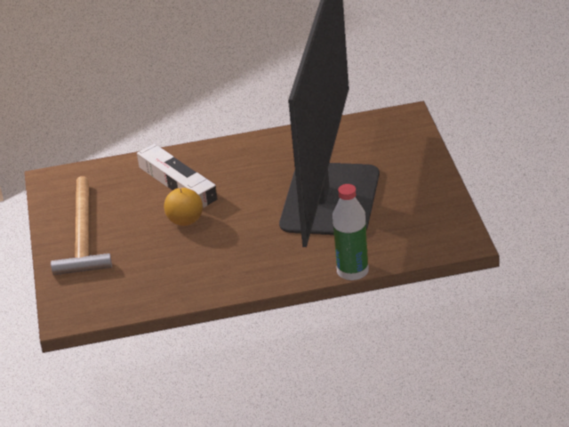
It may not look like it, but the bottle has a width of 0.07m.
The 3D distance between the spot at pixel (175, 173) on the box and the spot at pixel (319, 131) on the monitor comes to 0.47m.
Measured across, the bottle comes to 0.07m.
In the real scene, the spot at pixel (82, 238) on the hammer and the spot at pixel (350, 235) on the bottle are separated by 0.68m, point to point.
